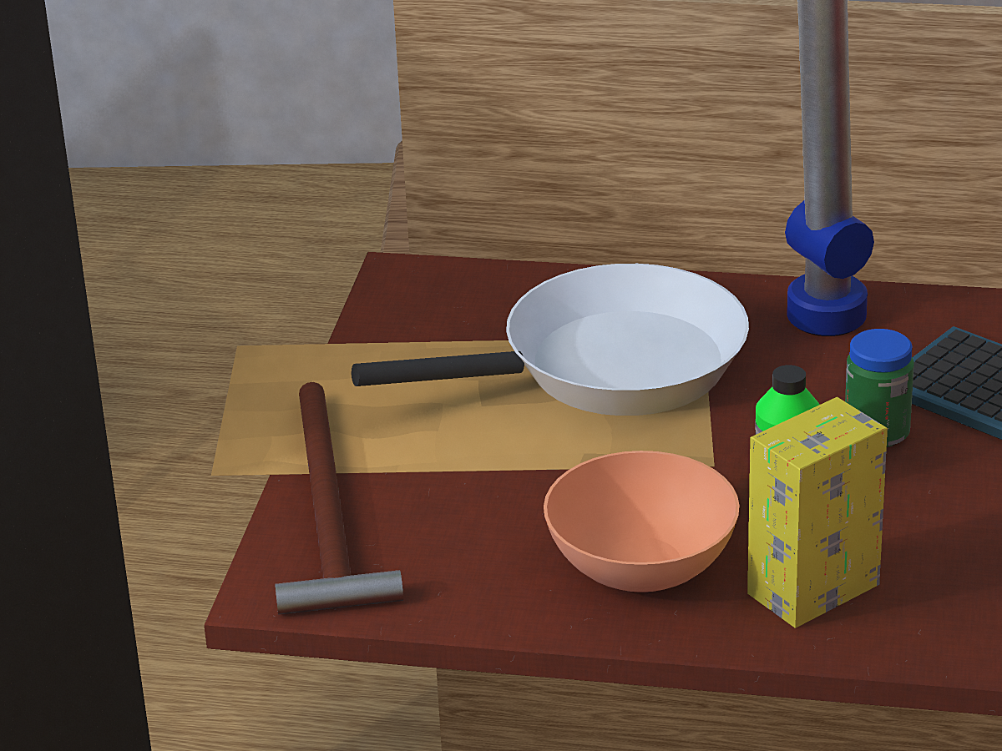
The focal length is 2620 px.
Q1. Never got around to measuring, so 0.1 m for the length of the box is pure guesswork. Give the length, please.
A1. around 0.18 m

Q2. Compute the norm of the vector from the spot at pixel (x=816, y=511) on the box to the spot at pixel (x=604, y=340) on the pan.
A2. around 0.5 m

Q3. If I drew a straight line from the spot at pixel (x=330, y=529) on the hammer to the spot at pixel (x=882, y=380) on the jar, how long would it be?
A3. around 0.53 m

